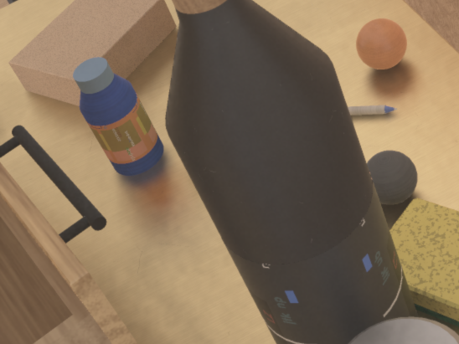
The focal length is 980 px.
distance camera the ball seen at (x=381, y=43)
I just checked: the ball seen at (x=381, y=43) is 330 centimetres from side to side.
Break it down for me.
330 centimetres can't be right, so I'll go by the picture.
Real span ≈ 4.1 cm
Edge pixels: (356, 43), (406, 43)
Span in pixels = 406 - 356 = 50 px
Depth = focal length · real span / span in pixels = 980 · 4.1 / 50 = 80.4 cm
